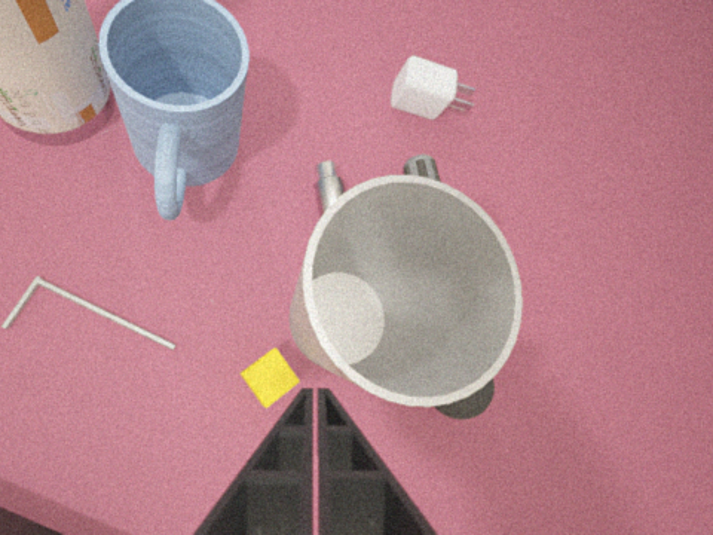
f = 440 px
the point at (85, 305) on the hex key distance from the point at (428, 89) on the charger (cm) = 25.2
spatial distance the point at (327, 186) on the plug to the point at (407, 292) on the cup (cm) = 8.2
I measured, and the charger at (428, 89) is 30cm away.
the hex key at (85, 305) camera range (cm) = 22.7
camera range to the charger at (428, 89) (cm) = 30
